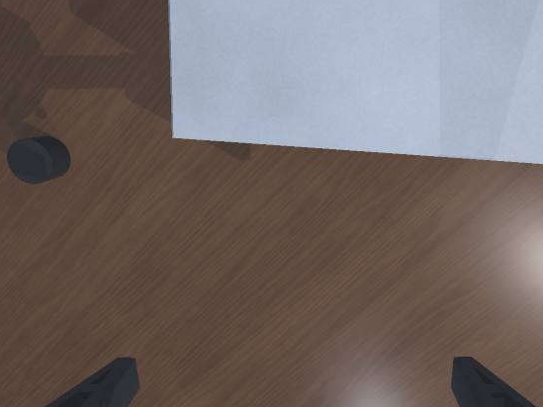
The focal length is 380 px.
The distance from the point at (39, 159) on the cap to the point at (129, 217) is 57mm.
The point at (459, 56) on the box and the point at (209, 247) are 183mm apart.
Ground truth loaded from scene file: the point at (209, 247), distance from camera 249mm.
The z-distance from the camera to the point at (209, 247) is 249mm.
